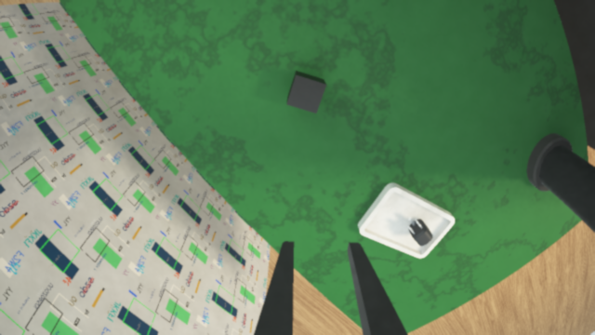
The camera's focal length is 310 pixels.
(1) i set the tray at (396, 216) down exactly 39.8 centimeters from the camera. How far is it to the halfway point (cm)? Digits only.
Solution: 19.9
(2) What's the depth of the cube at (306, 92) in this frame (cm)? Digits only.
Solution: 29.7
